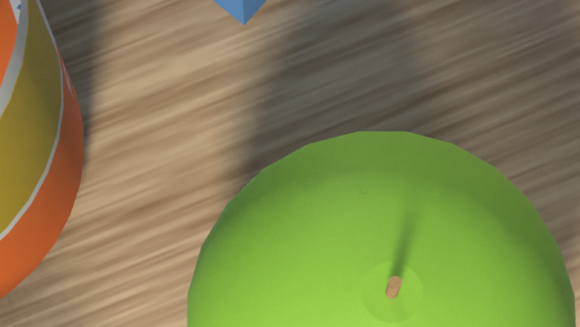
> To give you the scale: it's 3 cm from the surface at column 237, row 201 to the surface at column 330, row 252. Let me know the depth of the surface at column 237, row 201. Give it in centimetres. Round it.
34
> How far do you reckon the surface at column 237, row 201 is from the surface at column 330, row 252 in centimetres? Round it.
3
